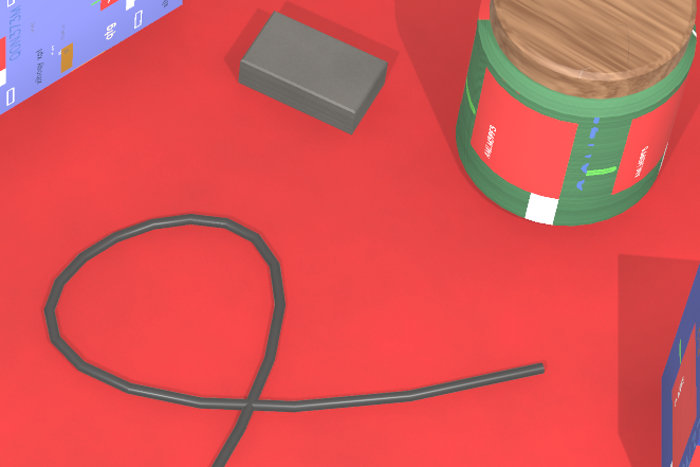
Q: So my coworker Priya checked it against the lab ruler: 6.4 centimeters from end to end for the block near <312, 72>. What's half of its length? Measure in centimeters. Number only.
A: 3.2
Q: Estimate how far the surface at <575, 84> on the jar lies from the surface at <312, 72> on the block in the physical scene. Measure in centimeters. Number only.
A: 15.7
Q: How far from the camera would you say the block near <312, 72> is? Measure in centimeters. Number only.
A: 155.8
